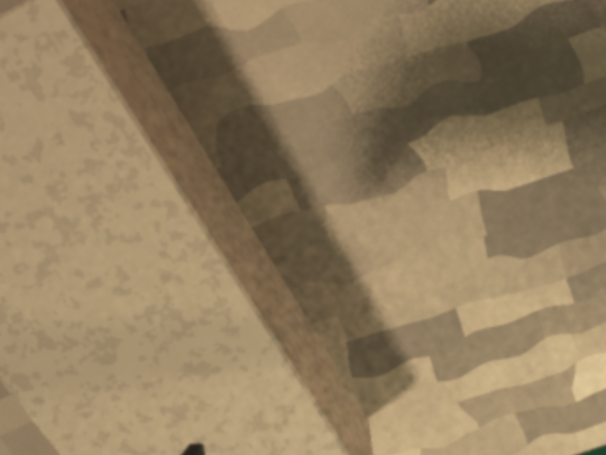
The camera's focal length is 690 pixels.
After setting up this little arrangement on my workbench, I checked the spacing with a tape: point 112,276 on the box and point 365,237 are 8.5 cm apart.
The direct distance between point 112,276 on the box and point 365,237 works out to 8.5 cm.
